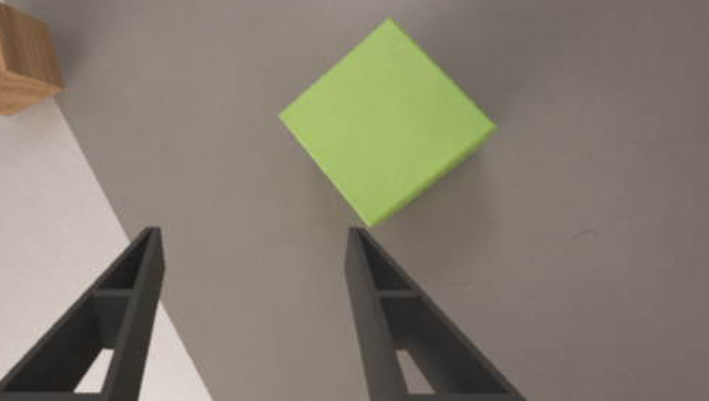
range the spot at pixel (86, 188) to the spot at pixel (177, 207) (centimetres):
5
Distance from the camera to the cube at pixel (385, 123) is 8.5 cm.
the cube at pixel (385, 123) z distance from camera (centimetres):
8.5
